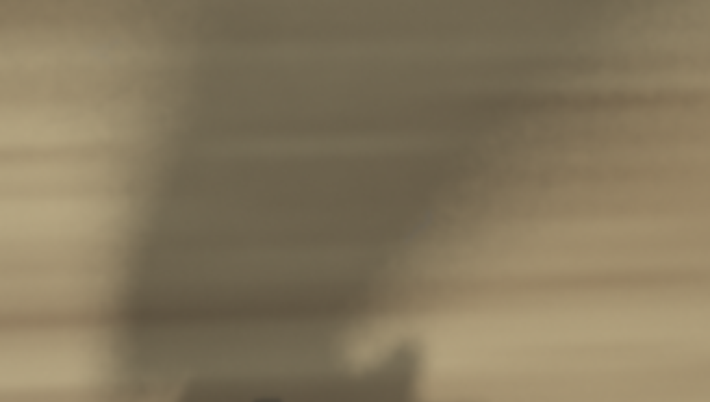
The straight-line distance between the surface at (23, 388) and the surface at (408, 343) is 3.6 cm.
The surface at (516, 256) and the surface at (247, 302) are 2.5 cm apart.
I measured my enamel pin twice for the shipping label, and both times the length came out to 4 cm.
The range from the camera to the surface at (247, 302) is 12.7 cm.
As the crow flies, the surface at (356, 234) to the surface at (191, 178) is 1.6 cm.
